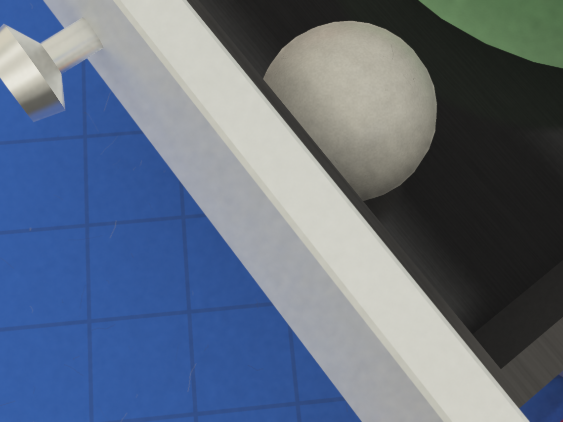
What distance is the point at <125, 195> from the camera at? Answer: approx. 37.8 centimeters
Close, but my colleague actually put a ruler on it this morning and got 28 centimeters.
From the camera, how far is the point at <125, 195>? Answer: 28 centimeters
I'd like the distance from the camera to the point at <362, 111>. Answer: approx. 14.2 centimeters
